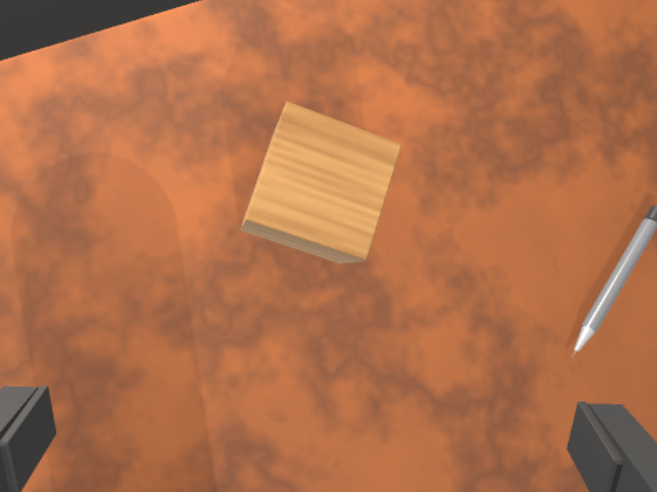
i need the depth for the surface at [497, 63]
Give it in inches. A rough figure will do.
12

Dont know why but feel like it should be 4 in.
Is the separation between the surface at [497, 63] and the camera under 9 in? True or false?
False.

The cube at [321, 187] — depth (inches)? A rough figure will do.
9

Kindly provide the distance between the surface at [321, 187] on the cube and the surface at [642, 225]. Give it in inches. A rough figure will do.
7

